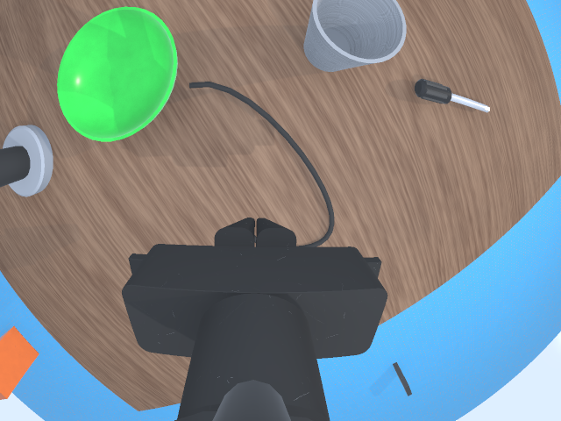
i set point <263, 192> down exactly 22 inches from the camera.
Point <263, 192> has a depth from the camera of 22 inches.
